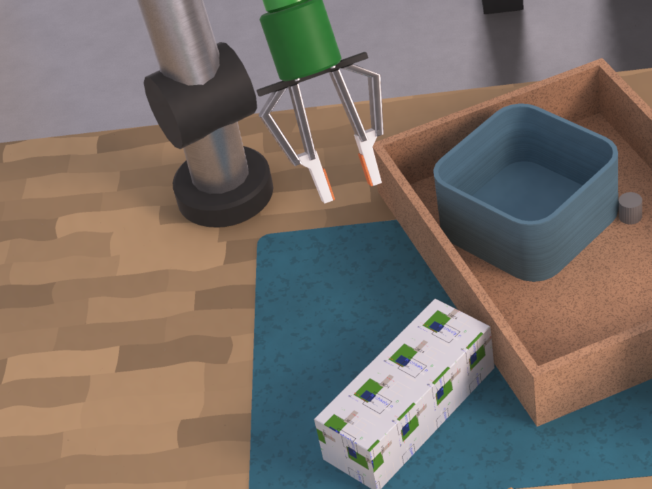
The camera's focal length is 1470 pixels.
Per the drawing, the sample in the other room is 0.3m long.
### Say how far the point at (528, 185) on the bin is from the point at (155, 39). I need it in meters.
about 0.5m

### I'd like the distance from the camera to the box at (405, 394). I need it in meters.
about 1.4m

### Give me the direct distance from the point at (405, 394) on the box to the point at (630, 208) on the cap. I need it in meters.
about 0.4m

